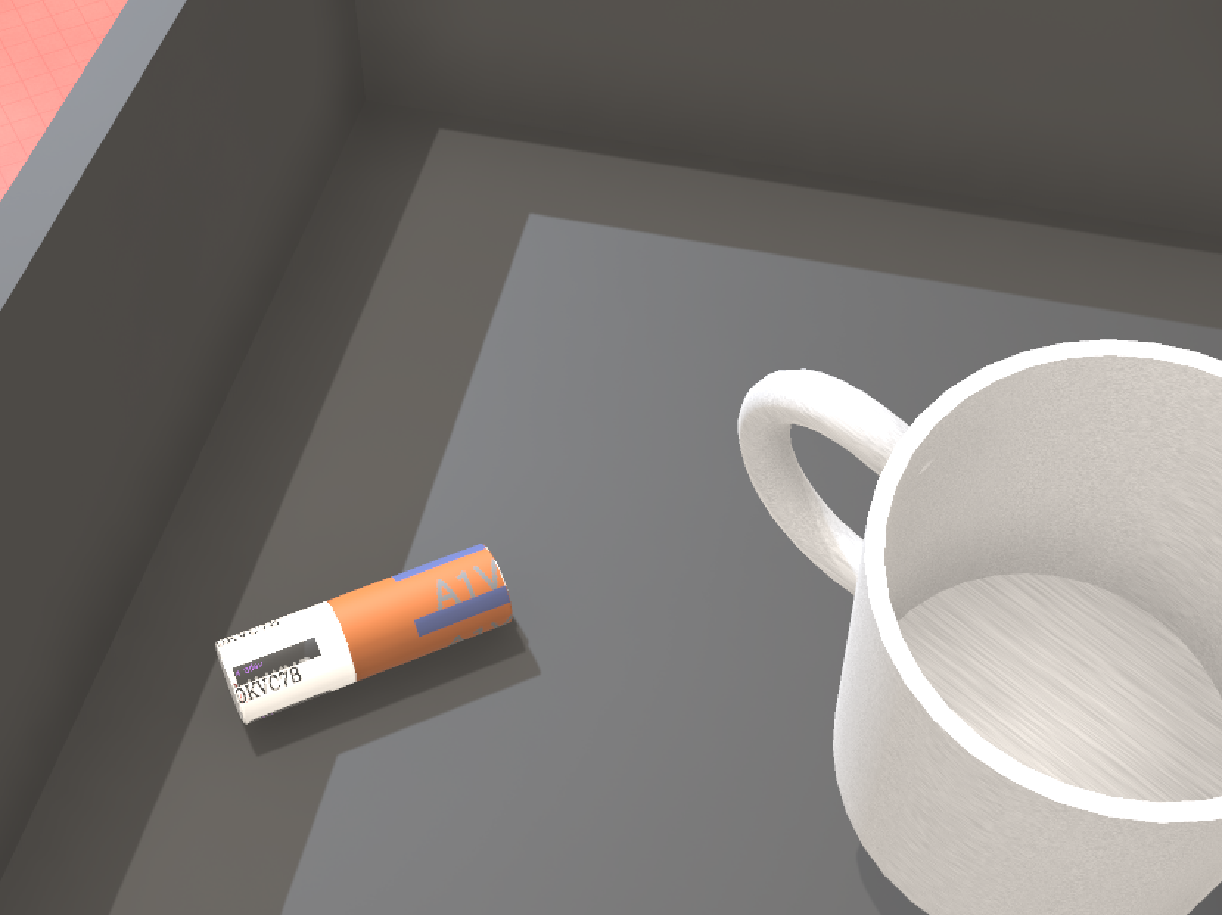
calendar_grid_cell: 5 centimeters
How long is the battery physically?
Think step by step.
Distance from the camera ≈ 40.3 cm
Opposite edges: (227, 684), (503, 580)
Apparent size = √((503 - 227)² + (684 - 580)²) = 295 px
Focal length ≈ 1680 px
Real size = distance from the camera · apparent size / focal length = 40.3 · 295 / 1680 = 7.1 cm
